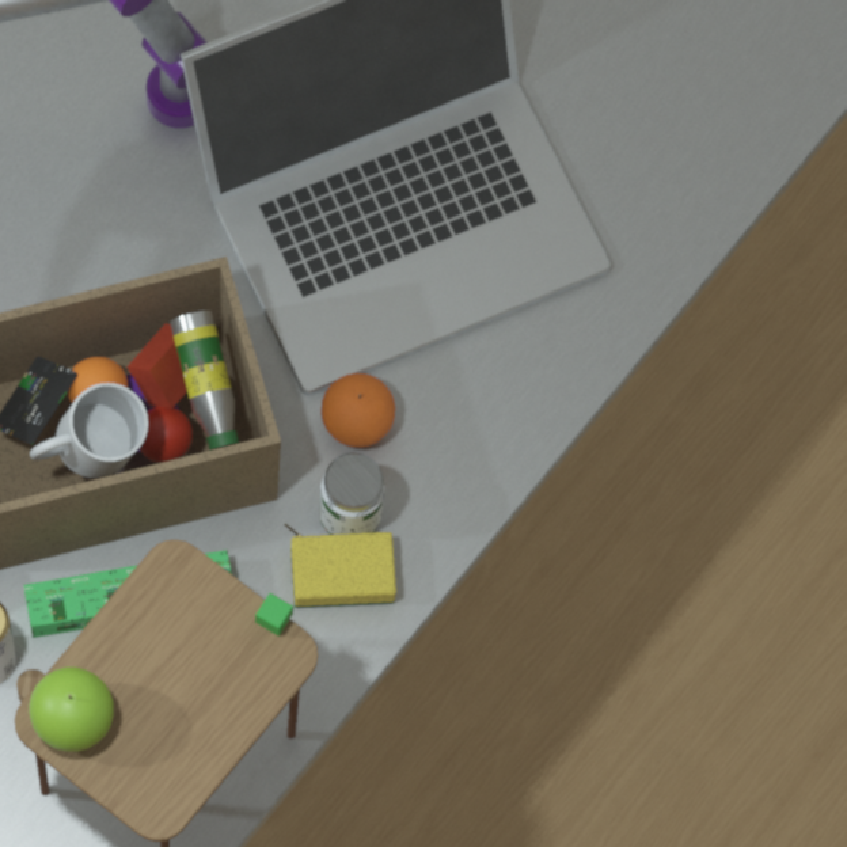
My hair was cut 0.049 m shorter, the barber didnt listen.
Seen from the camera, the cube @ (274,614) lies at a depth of 3.5 m.
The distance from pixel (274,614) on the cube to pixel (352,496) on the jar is 0.3 m.
